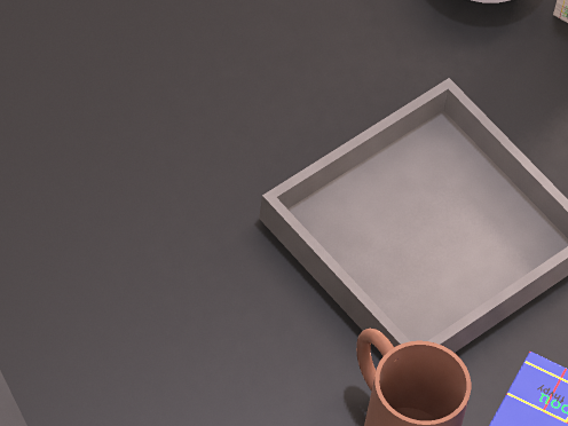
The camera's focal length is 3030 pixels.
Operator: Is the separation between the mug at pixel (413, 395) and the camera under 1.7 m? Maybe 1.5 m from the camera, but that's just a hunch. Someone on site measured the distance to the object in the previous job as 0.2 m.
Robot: No.
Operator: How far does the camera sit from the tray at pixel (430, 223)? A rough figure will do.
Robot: 2.2 m.
